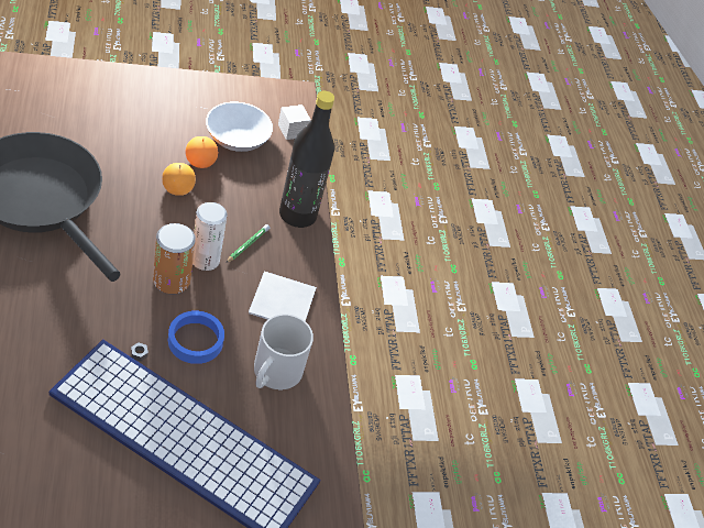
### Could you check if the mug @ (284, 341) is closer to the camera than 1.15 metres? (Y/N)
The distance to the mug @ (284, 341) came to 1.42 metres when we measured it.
N

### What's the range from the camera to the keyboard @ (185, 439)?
1.29 metres

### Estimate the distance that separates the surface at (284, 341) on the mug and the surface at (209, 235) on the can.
0.19 metres

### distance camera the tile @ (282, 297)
1.49 metres

